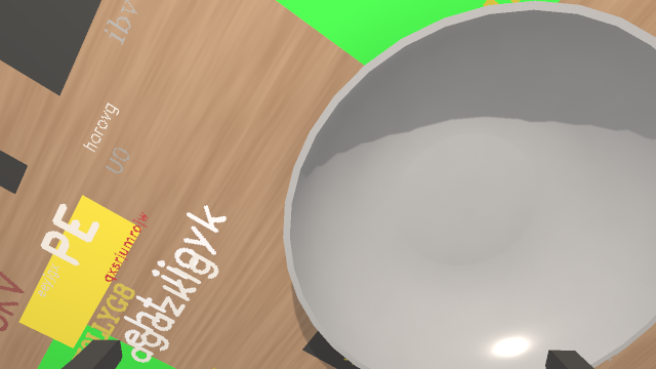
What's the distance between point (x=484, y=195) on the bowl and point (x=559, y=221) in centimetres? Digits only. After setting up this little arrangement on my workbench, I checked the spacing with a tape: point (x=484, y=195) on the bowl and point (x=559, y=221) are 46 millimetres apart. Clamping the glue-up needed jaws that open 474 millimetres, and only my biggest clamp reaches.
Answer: 4.6
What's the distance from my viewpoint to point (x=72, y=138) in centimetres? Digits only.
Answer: 19.9
